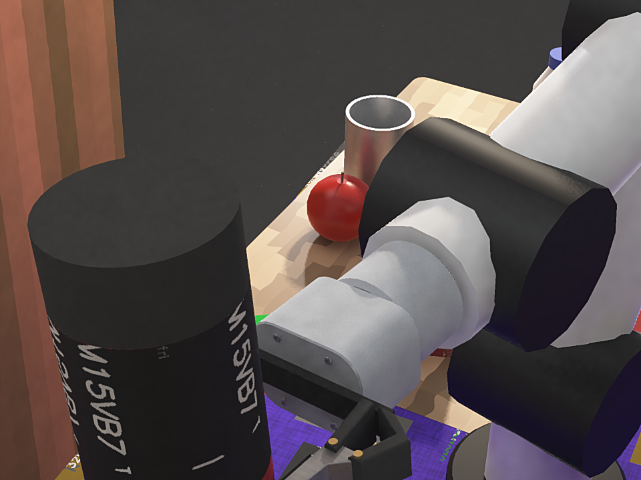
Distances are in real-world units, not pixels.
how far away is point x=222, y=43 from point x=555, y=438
243.8 cm
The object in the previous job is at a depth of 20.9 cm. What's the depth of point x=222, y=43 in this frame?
324.4 cm
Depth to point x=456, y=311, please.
73.9 cm
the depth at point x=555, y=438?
91.6 cm
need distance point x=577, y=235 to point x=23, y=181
94.5 cm
